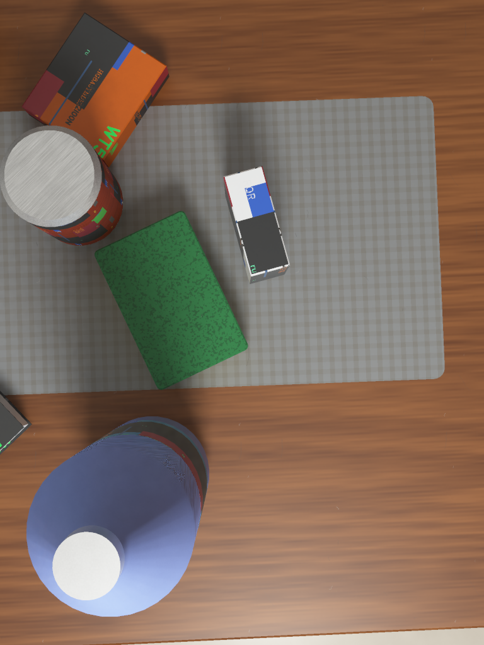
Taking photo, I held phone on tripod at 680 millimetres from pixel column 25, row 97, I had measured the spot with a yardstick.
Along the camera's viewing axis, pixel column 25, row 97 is 680 millimetres out.
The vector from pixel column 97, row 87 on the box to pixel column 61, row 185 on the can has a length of 117 millimetres.
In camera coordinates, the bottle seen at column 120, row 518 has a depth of 418 millimetres.
